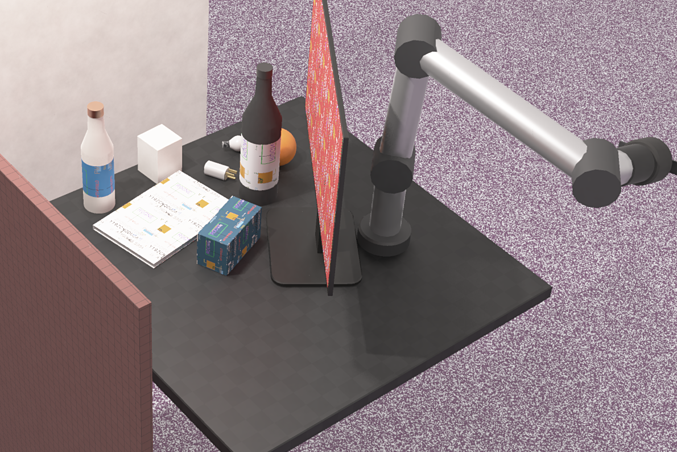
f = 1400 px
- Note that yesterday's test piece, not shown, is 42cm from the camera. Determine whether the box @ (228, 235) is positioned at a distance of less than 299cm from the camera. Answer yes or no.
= yes
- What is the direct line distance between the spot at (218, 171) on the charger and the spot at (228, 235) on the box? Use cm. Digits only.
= 26
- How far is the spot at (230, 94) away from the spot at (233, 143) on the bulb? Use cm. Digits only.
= 169
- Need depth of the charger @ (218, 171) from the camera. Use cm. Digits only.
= 278
